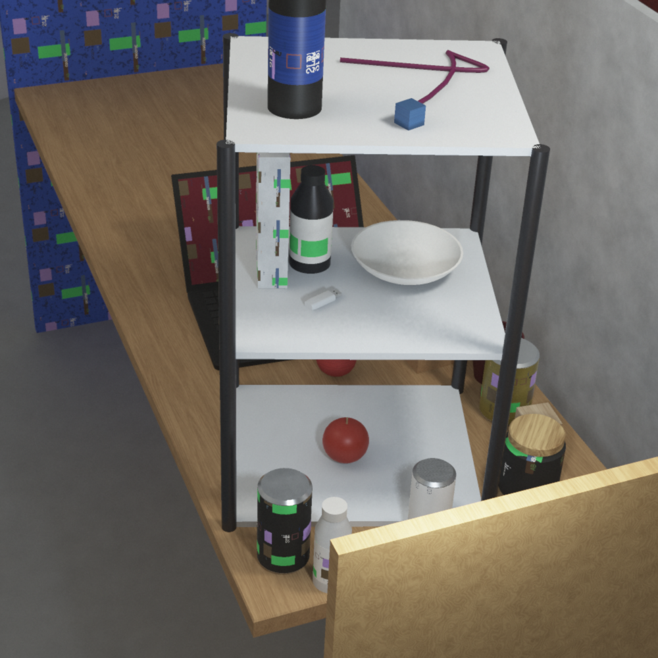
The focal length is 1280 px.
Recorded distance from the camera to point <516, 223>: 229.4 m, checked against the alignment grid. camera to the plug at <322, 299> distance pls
156.8 cm

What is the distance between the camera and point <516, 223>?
It looks closer to 229.4 cm, so I'd double-check that 229.4 m.

